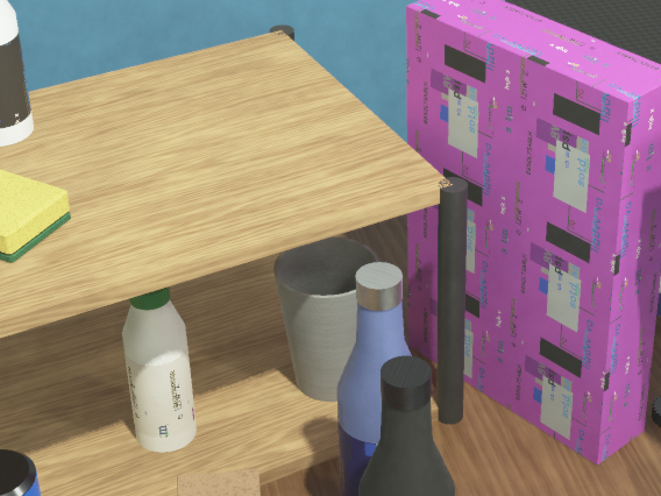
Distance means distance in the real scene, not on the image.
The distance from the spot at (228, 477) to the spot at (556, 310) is 0.276m.
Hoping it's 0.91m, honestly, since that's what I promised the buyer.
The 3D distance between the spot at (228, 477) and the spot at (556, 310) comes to 0.276m.
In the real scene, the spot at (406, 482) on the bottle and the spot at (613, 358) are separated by 0.257m, point to point.
